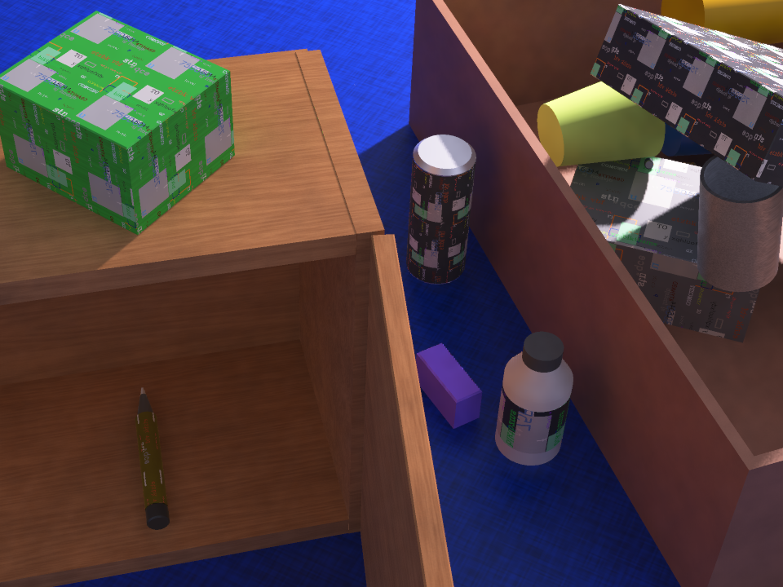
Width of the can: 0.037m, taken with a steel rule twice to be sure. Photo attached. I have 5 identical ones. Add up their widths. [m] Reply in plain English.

Going by the figure you gave, it's 0.185m.

